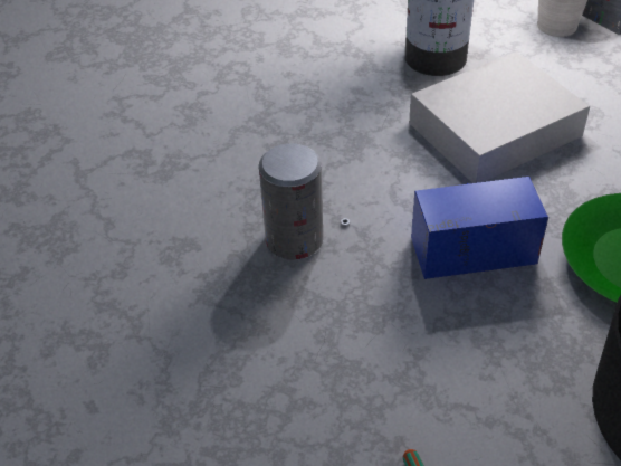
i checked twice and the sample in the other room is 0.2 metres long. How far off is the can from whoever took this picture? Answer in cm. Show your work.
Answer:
Physical size ≈ 13.2 cm
Endpoints: (289, 143), (293, 259)
Size in pixels = √((293 - 289)² + (259 - 143)²) = 116 px
Focal length ≈ 880 px
Distance = focal length × physical size / size in pixels = 880 × 13.2 / 116 = 100.1 cm
